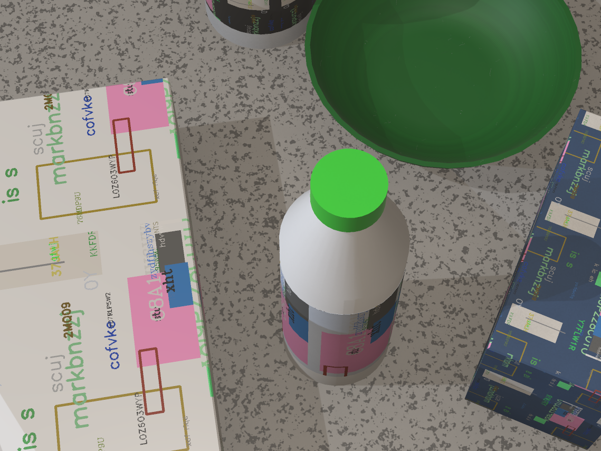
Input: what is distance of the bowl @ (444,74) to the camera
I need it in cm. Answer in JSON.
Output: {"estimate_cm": 65.9}
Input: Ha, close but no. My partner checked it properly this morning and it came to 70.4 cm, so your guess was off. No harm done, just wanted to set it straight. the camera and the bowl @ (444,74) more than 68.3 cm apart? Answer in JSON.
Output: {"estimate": true}
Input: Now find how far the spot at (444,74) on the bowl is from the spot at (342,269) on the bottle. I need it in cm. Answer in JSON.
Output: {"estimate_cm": 24.5}
